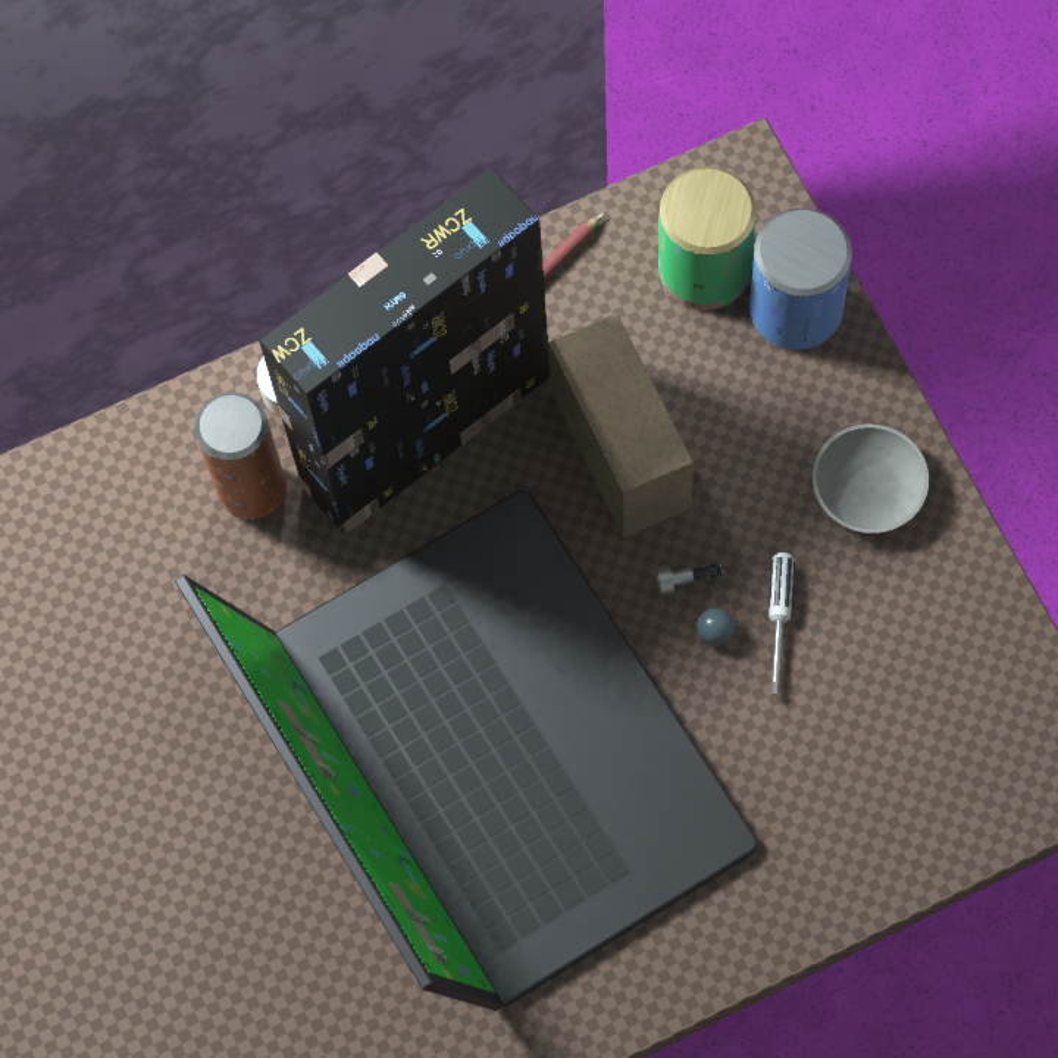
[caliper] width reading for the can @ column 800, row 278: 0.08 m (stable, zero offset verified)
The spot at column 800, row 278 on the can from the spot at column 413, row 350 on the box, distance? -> 0.36 m
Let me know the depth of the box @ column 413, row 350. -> 2.32 m
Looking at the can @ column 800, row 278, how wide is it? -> 0.08 m
